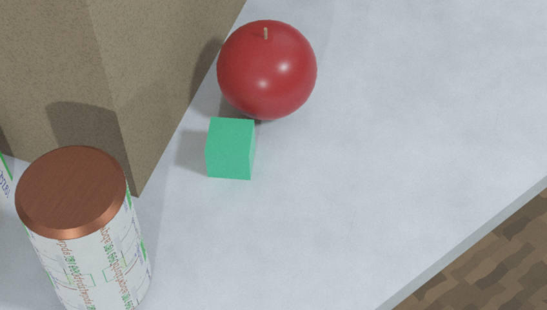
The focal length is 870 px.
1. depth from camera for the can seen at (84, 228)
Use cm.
49.7 centimeters
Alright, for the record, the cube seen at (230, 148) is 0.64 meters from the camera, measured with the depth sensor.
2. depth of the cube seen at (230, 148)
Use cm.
64 centimeters
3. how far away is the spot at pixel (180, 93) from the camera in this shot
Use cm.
67.7 centimeters
